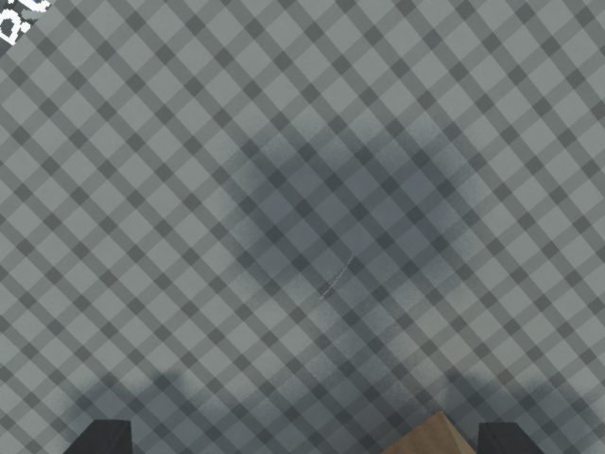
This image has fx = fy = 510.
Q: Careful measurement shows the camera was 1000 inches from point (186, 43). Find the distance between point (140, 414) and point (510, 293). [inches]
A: 4.1 inches.
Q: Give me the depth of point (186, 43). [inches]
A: Roughly 4.8 inches. The 1000 inches figure must have the wrong number or unit.
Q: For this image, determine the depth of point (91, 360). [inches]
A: 5.3 inches.
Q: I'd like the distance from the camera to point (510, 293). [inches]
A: 5.2 inches.
